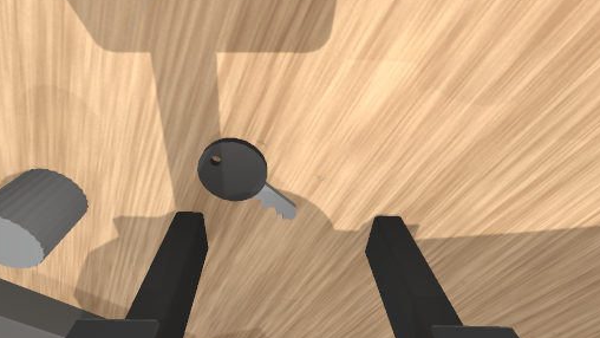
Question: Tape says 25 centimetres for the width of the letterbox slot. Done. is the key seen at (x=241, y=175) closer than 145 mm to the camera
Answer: Yes

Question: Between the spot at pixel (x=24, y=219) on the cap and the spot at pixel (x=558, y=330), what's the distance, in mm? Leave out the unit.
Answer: 269

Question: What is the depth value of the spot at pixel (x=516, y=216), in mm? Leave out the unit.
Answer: 124

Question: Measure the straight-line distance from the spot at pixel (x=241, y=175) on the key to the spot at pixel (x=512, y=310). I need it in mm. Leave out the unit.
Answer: 168

